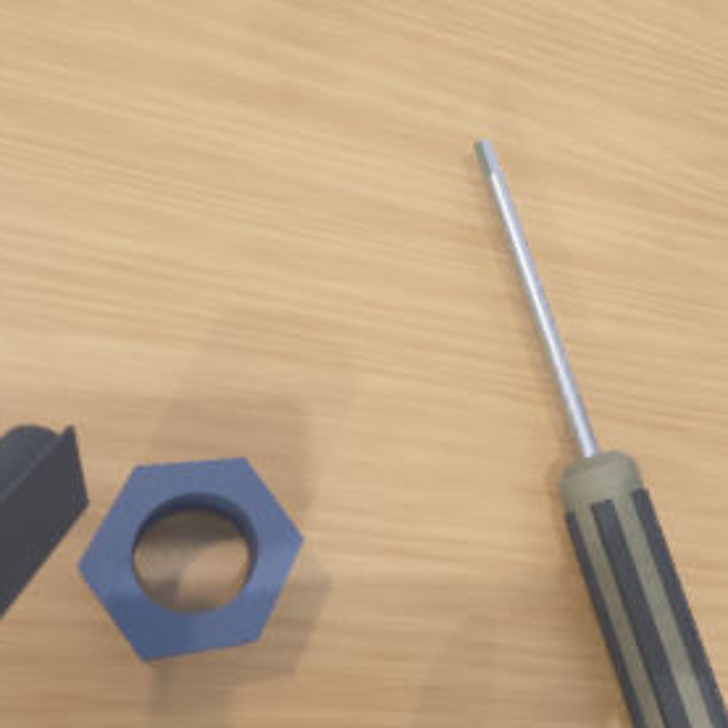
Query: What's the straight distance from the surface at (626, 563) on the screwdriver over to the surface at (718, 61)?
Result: Straight line: 17.2 centimetres.
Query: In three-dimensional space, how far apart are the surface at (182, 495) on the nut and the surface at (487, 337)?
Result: I'd say 8 centimetres.
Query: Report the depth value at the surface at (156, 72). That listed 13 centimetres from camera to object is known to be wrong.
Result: The depth is 20.5 centimetres.
